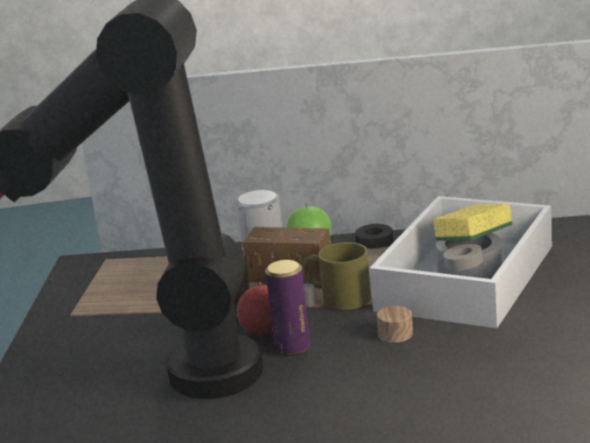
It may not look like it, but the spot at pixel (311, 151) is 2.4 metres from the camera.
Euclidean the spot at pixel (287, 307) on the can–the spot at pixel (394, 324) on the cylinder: 0.16 metres.
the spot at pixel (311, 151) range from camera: 2.4 metres.
